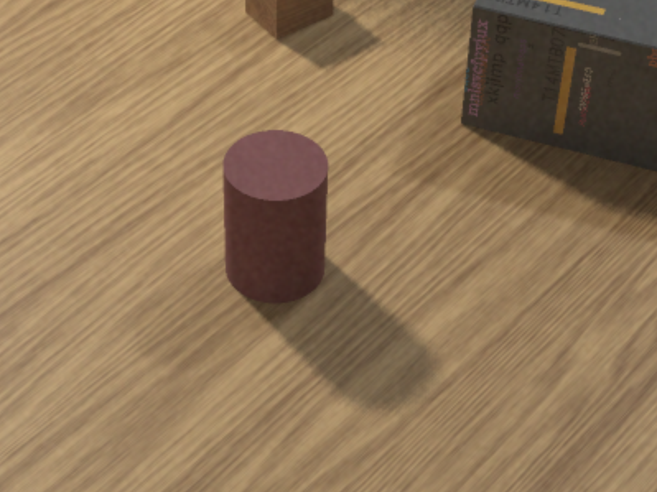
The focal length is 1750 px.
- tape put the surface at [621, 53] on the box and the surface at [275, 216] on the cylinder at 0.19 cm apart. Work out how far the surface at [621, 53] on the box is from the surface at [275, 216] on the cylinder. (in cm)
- That 0.19 cm doesn't fit this picture. I'd estimate 17.6 cm.
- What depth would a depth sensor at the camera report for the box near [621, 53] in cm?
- The box near [621, 53] sits about 76.3 cm away.
